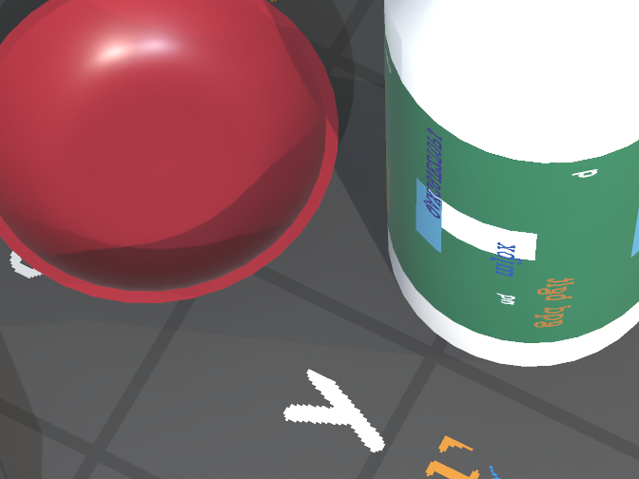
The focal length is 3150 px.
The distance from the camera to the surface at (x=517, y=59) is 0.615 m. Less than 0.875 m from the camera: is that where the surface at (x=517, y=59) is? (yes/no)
Yes
